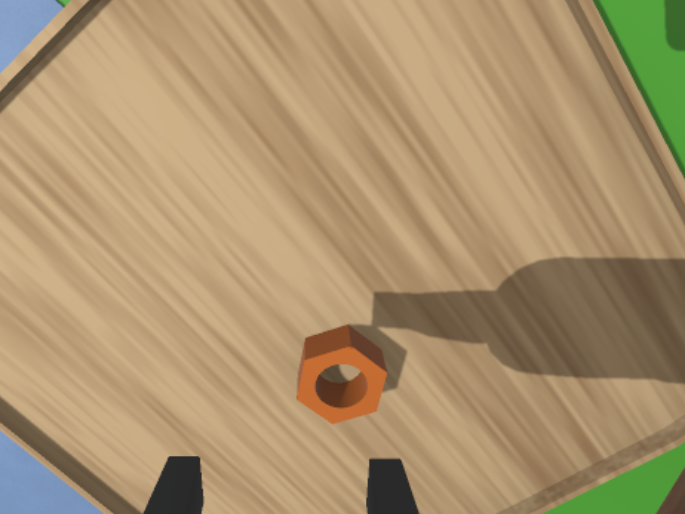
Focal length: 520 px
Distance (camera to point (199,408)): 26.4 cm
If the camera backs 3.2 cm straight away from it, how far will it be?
29.6 cm.
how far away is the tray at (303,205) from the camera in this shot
Approximately 22.8 cm.
